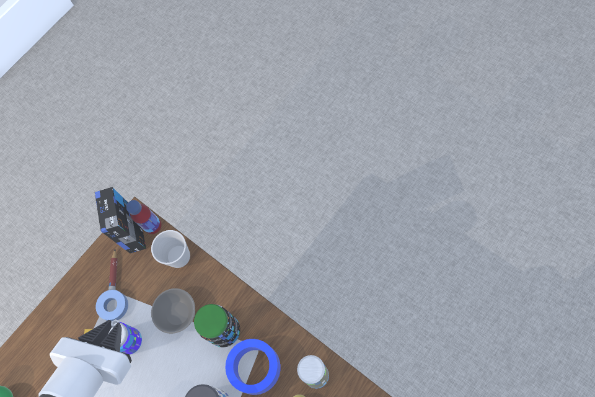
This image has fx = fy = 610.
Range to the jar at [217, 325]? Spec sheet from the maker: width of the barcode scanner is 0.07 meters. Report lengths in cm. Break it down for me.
True size ≈ 7.0 cm
Edge pixels: (205, 339), (228, 312)
Size in the image = √((228 - 205)² + (339 - 312)²) = 35 px
Distance from the camera = focal length × true size / size in the image = 610 × 7.0 / 35 = 122.0 cm
